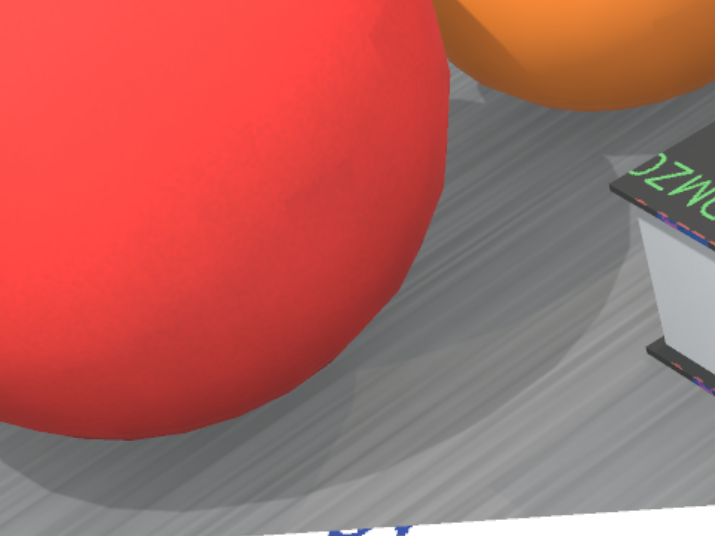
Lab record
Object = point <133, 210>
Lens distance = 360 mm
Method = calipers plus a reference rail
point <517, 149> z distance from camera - 441 mm
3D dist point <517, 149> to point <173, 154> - 92 mm
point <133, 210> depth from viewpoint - 360 mm
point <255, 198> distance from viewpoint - 363 mm
